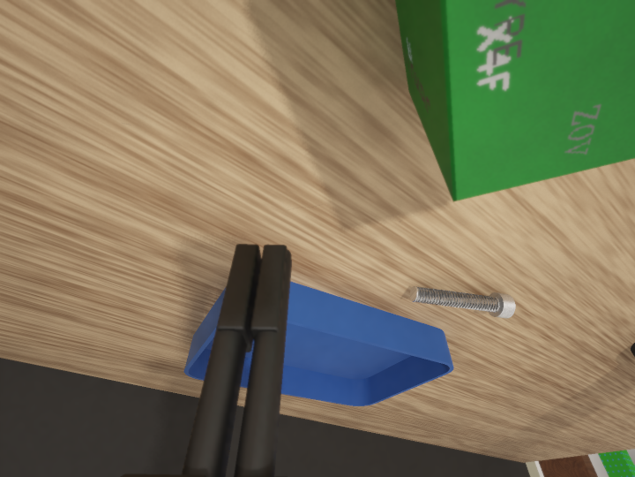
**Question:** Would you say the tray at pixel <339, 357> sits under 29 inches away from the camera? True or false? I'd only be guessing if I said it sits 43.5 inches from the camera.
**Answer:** true

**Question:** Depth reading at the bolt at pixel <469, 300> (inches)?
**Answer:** 9.7

